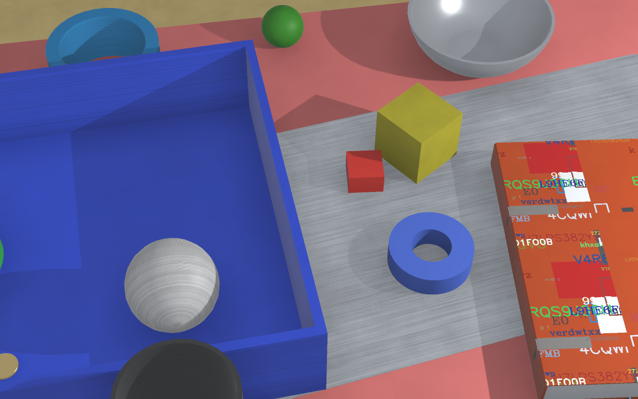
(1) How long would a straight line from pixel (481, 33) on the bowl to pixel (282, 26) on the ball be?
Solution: 0.193 m
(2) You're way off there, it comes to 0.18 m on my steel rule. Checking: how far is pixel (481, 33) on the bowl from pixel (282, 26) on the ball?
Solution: 0.18 m
